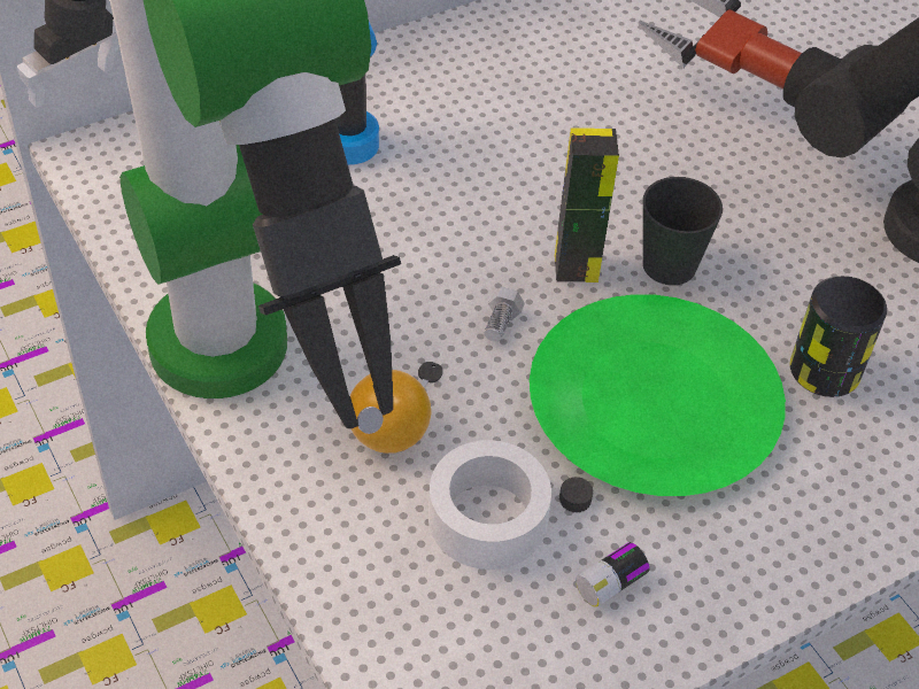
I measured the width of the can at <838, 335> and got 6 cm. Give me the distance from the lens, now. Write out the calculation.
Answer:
Actual size ≈ 6.0 cm (from the question)
Endpoints: (801, 324), (872, 348)
Size in the image = √((872 - 801)² + (348 - 324)²) = 75 px
Focal length ≈ 1480 px
Distance from the camera = focal length × actual size / size in the image = 1480 × 6.0 / 75 = 118.4 cm
